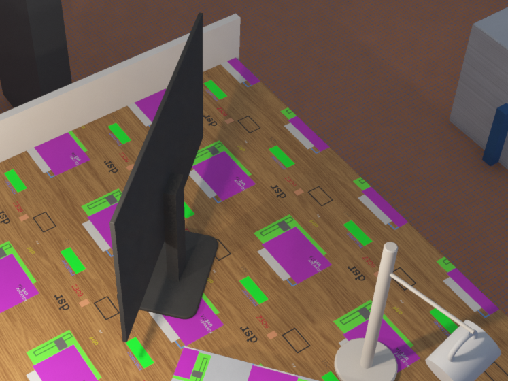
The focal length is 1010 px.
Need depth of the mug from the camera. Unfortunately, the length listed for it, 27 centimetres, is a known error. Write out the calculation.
True span ~ 11.0 cm
Edge pixels: (440, 379), (486, 333)
Apparent span = sqrt((486 - 440)**2 + (379 - 333)**2) = 65 px
Depth = focal length * true span / apparent span = 1010 * 11.0 / 65 = 170.9 cm
